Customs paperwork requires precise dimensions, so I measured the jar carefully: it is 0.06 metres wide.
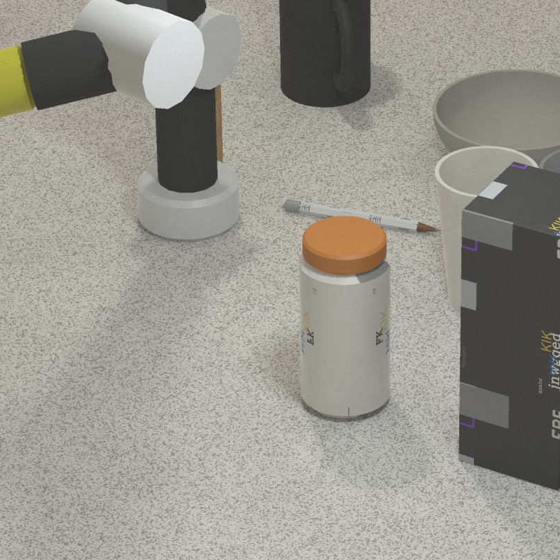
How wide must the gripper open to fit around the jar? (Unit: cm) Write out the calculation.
Real size = 6.0 cm (your figure)
So the width is 6.0 cm.
